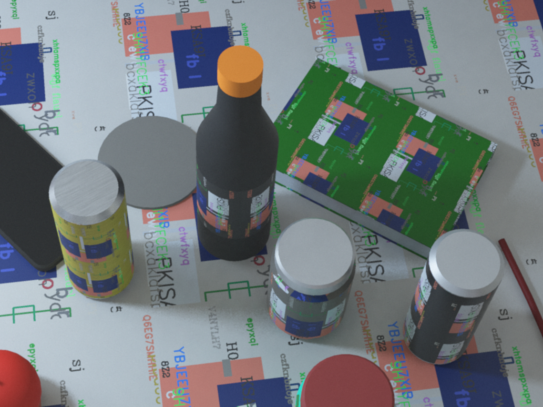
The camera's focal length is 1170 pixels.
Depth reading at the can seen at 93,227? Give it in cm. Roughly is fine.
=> 82 centimeters
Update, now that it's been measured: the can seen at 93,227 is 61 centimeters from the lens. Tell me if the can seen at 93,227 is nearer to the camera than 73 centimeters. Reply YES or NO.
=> YES
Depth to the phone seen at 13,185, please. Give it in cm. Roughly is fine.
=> 72 centimeters
